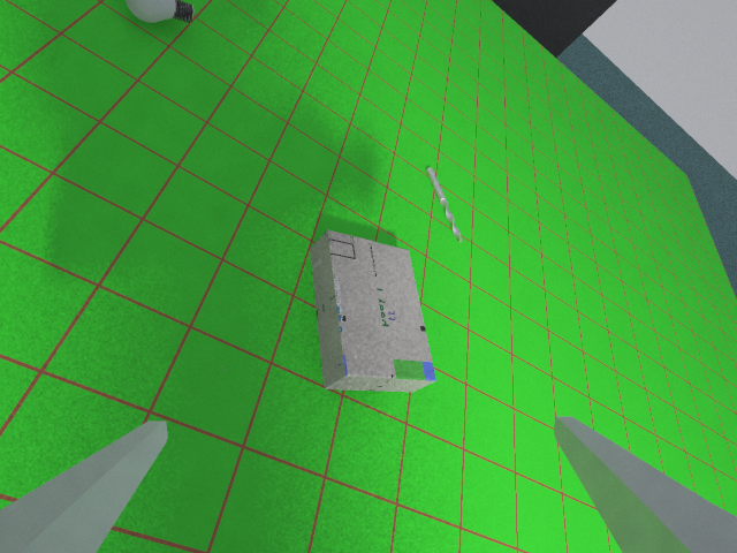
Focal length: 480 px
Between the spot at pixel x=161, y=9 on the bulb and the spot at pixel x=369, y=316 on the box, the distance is 0.228 metres.
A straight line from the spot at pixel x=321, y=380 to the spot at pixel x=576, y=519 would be 0.199 metres long.
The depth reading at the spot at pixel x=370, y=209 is 0.346 metres.
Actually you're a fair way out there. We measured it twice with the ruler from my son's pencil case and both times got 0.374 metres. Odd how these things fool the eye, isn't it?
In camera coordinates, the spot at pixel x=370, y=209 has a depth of 0.374 metres.
